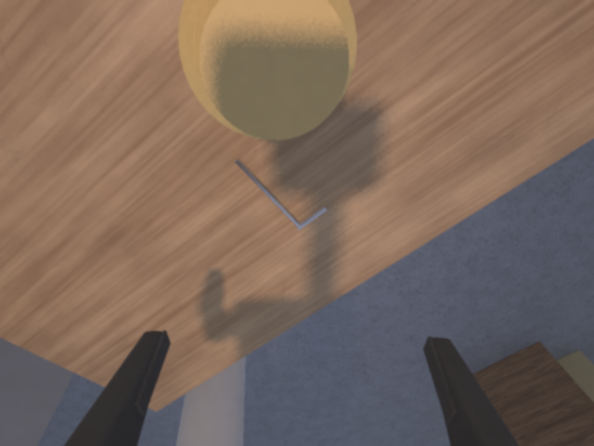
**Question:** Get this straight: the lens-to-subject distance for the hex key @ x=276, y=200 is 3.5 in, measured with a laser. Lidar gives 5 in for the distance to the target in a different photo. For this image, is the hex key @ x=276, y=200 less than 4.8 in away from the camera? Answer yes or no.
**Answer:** Yes

